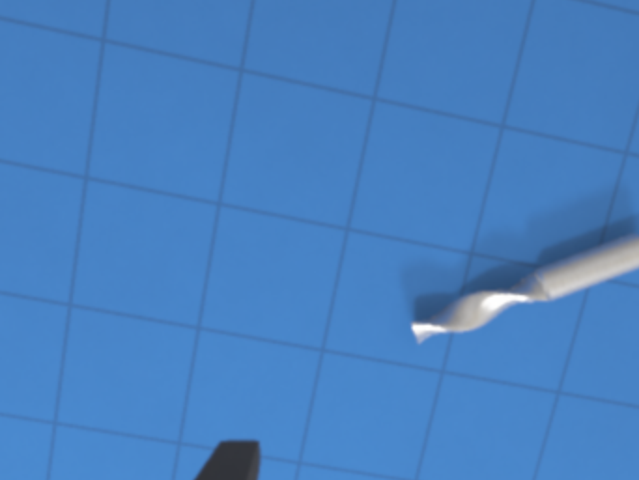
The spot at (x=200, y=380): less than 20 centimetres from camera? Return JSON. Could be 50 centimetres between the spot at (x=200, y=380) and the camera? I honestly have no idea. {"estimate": false}
